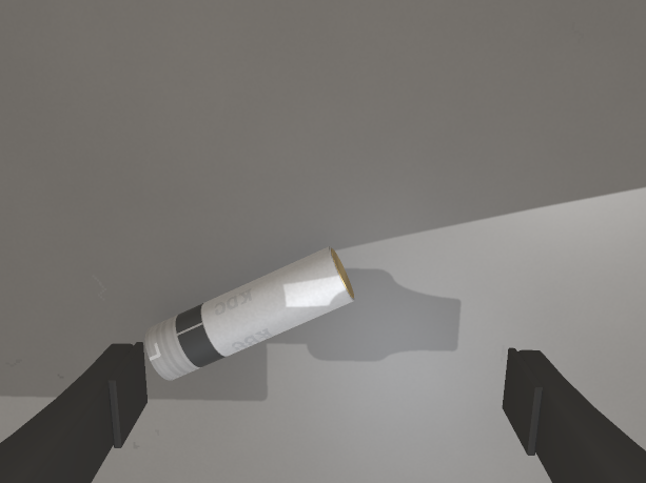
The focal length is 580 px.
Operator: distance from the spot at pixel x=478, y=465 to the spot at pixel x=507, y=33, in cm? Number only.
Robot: 11.2
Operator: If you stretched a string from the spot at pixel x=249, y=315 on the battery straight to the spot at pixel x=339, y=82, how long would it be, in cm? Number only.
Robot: 5.8
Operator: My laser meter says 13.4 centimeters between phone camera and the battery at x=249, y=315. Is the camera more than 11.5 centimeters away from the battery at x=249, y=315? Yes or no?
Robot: Yes
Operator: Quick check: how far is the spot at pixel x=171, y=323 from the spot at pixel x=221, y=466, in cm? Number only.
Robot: 4.9
